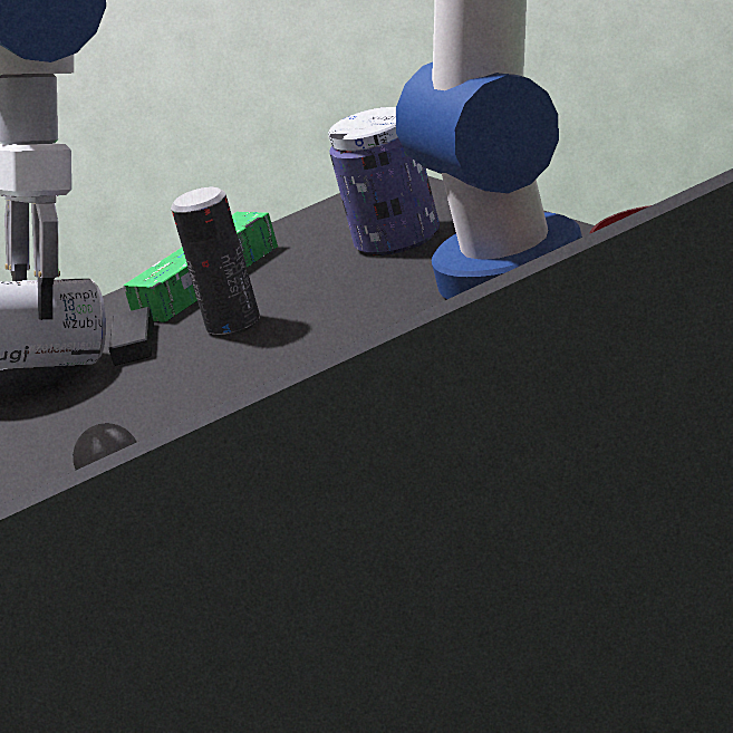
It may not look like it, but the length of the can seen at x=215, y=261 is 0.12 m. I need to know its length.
0.12 m
